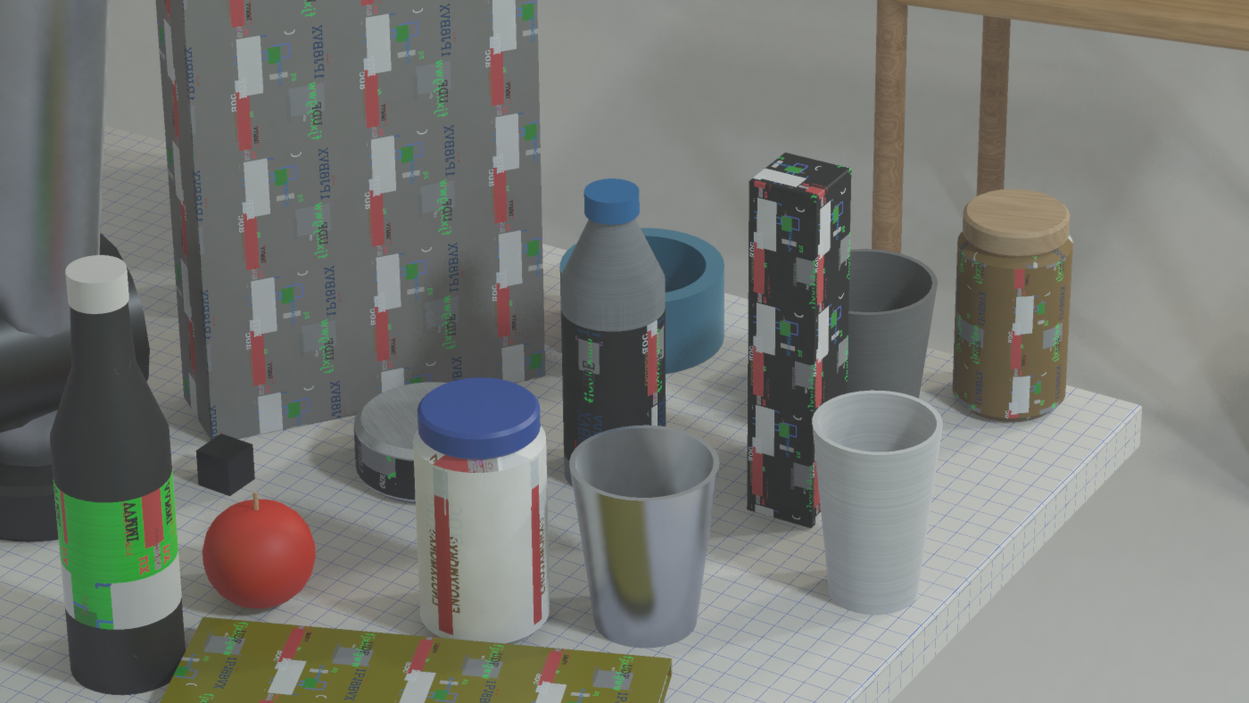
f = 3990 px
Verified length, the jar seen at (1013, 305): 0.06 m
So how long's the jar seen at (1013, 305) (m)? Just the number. 0.06
